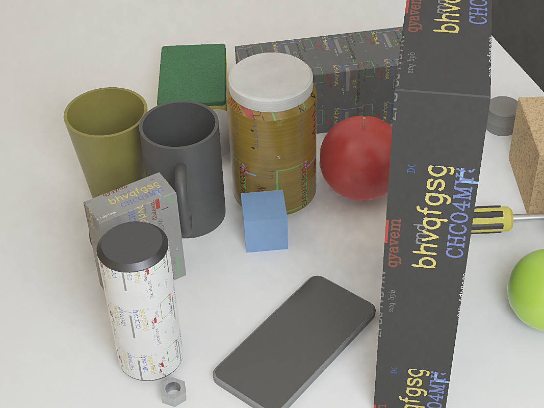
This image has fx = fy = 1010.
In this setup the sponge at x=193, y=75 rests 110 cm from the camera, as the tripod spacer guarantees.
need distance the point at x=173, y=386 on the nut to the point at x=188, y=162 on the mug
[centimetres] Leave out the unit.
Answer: 20
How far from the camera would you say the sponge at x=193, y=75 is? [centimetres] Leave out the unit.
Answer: 110
